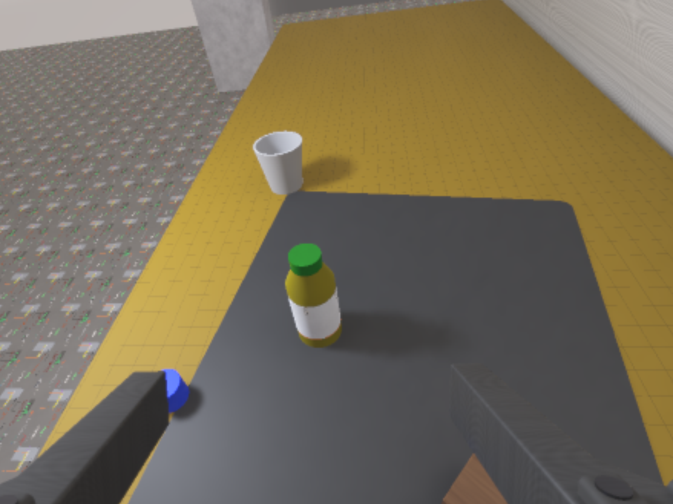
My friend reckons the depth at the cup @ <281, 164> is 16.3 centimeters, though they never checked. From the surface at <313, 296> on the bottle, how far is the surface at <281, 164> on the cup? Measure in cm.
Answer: 28.5 centimeters.
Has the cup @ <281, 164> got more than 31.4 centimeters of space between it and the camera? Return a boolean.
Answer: True
